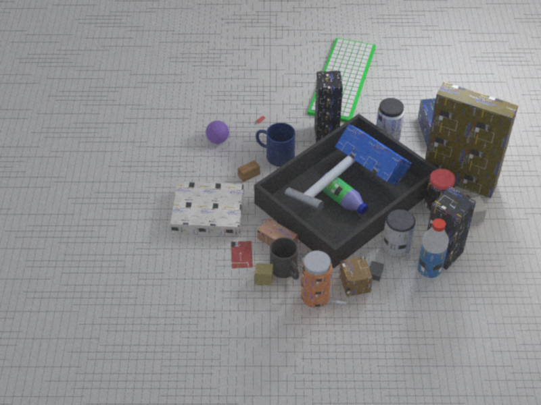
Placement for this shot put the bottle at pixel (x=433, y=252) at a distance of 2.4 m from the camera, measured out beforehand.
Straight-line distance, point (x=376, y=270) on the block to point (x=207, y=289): 0.5 m.
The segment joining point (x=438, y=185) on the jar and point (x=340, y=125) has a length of 0.5 m.
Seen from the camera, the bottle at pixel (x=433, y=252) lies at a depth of 2.4 m.
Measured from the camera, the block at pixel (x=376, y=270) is 2.5 m away.
